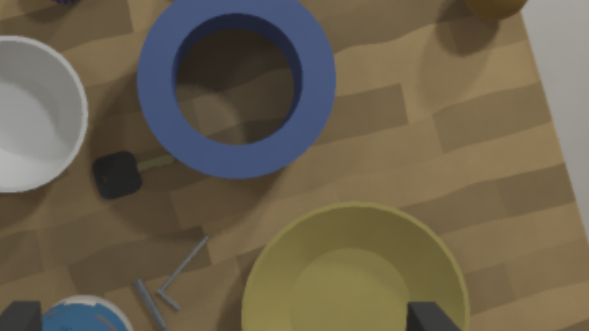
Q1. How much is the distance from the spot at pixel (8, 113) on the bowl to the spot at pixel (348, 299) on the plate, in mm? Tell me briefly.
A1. Around 245 mm.

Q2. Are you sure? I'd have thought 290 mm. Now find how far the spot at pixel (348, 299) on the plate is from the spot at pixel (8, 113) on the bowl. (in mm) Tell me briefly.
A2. Estimated: 245 mm.

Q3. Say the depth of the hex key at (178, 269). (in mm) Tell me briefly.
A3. Maybe 439 mm.

